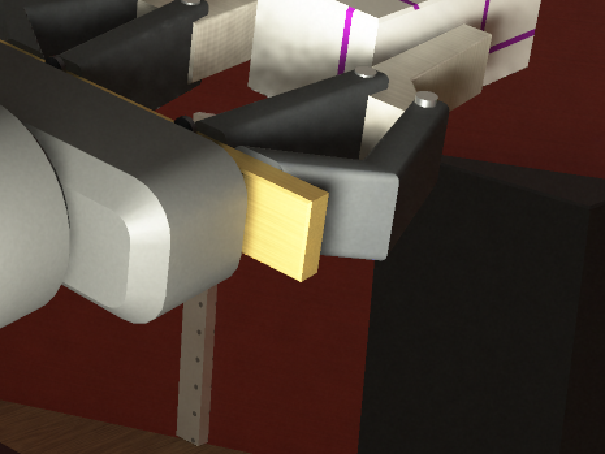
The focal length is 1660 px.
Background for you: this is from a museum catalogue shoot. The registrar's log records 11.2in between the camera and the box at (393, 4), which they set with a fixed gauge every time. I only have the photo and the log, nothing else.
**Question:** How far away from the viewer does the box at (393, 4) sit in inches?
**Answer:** 11.2in

